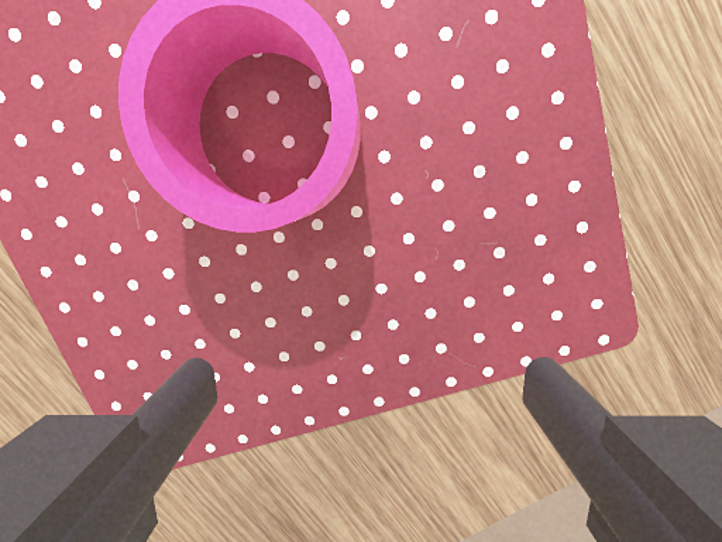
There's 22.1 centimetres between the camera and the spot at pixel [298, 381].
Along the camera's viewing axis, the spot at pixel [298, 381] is 22.1 centimetres out.
